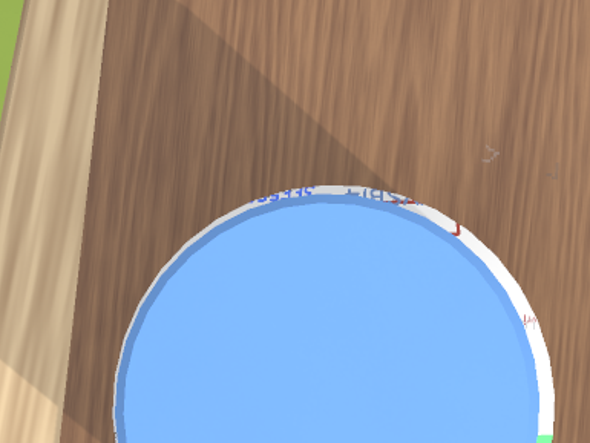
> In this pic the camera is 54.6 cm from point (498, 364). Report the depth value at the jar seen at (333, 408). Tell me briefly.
It's 54.9 cm away.
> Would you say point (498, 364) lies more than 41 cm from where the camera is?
Yes
